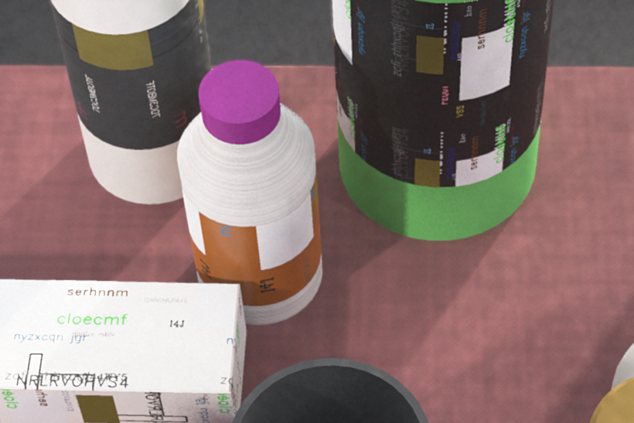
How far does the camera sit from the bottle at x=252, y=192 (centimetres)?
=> 68.6 cm
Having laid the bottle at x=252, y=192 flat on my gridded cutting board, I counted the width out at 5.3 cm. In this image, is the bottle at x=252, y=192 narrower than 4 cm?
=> no
